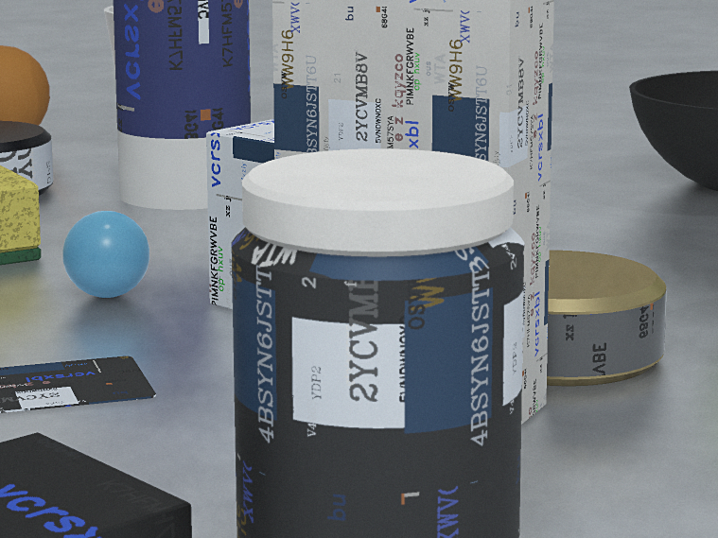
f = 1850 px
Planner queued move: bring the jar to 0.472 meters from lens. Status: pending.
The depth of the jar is 0.487 meters.
